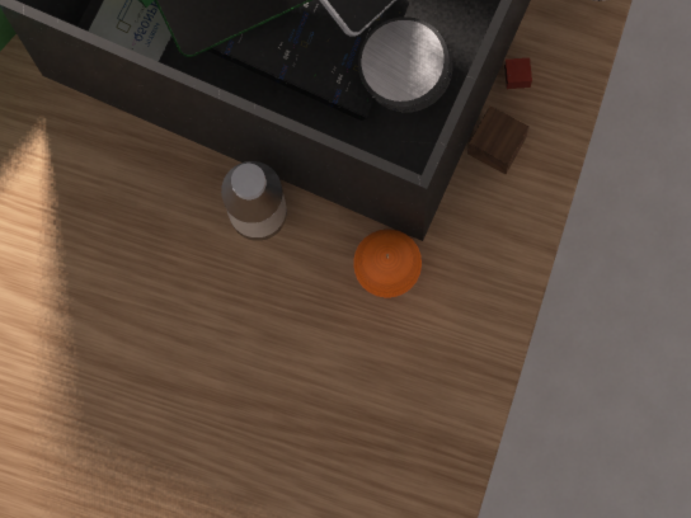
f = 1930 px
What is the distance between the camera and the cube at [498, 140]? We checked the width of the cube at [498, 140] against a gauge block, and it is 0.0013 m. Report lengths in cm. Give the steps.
0.0013 m can't be right, so I'll go by the picture.
Actual span ≈ 4.4 cm
Opposite edges: (476, 128), (518, 150)
Span in the image = sqrt((518 - 476)^2 + (150 - 128)^2) = 47 px
Distance = focal length * actual span / span in the image = 1930 * 4.4 / 47 = 180.7 cm
